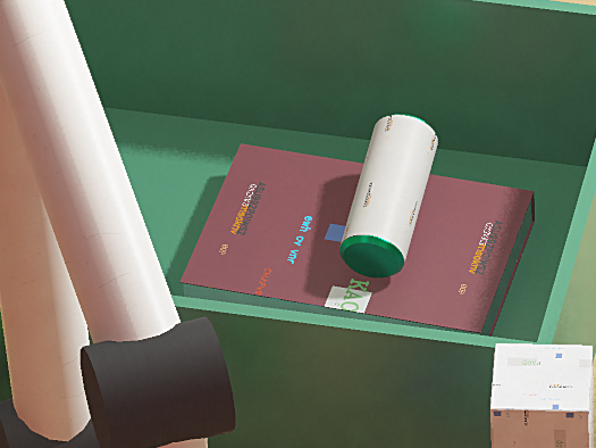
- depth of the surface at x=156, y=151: 14.6 feet
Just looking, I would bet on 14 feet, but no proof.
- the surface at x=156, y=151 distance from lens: 14.6 feet
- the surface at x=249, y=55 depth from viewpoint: 14.4 feet
